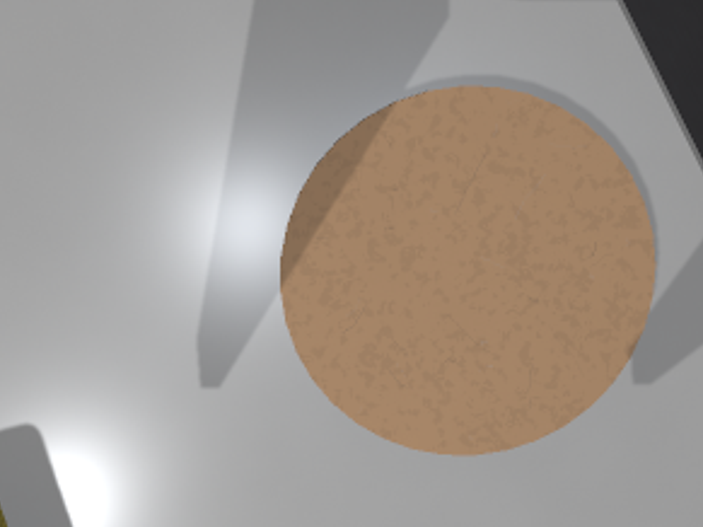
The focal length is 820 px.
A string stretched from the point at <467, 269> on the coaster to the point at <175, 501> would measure 4 in.
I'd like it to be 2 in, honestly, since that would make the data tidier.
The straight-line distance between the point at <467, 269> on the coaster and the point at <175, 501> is 4 in.
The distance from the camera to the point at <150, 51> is 7 in.
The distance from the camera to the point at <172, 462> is 8 in.
